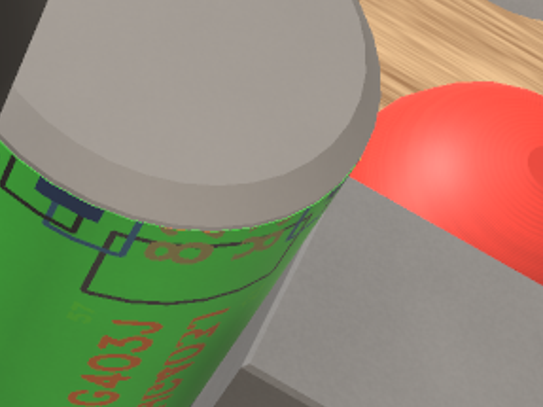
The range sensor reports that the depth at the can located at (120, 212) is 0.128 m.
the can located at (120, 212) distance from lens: 0.128 m
